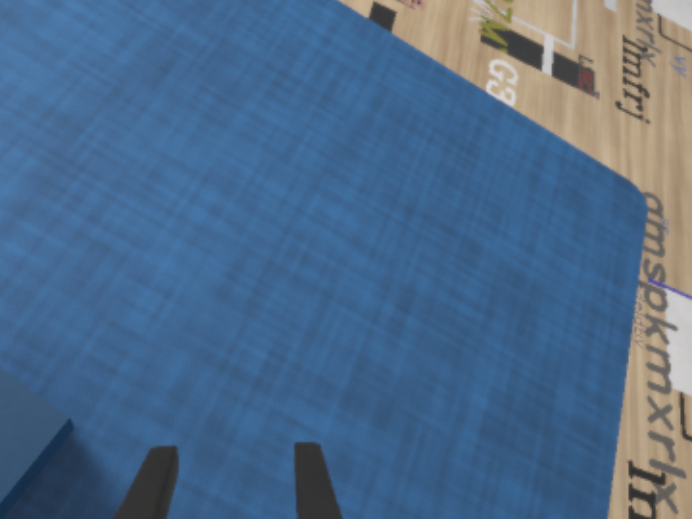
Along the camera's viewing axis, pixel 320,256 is 27 cm out.
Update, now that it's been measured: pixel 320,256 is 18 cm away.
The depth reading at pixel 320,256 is 18 cm.
